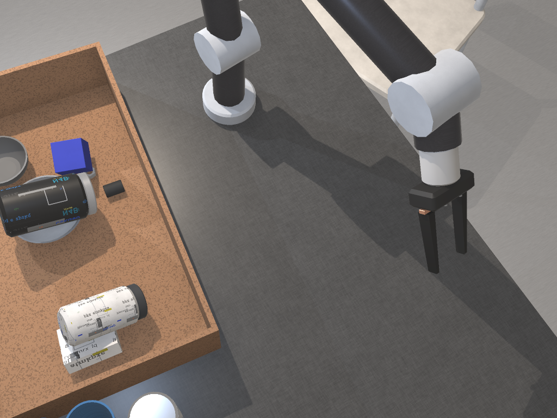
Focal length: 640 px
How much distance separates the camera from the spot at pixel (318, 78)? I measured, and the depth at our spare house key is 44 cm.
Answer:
133.6 cm
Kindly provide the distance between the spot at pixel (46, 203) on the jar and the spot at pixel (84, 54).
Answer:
31.8 cm
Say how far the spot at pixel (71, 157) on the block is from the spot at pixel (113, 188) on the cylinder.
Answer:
9.3 cm
